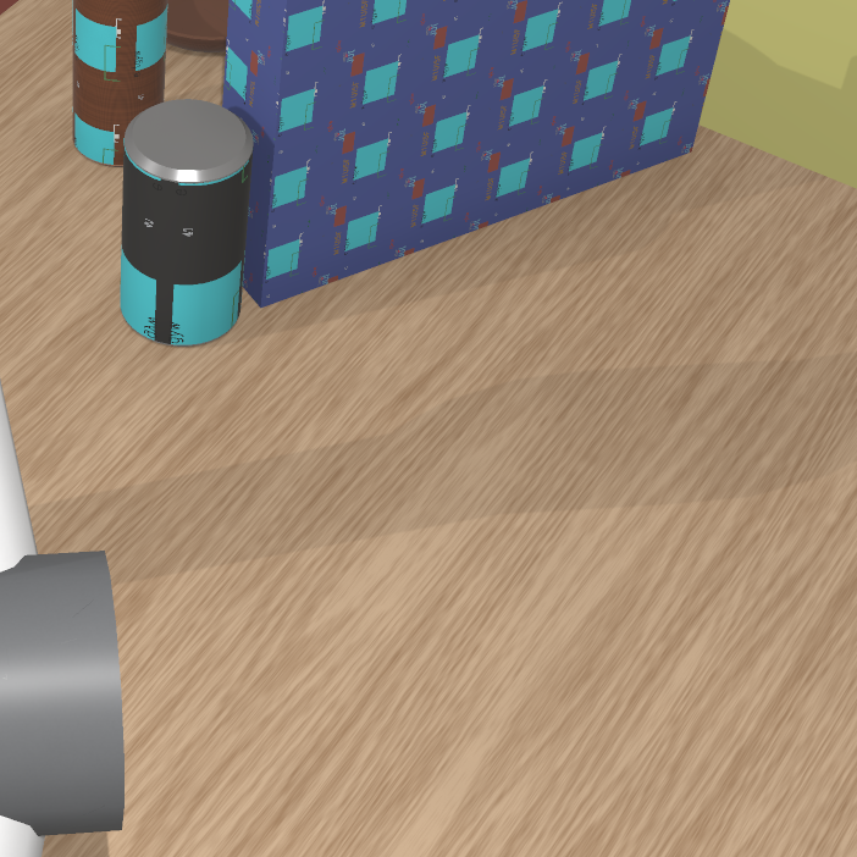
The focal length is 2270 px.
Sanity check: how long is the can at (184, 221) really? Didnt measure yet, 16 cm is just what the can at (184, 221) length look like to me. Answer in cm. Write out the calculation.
Depth ≈ 119.3 cm
Opposite edges: (183, 346), (189, 99)
Size in the image = √((189 - 183)² + (346 - 99)²) = 247 px
Real size = depth × size in the image / focal length = 119.3 × 247 / 2270 = 13.0 cm
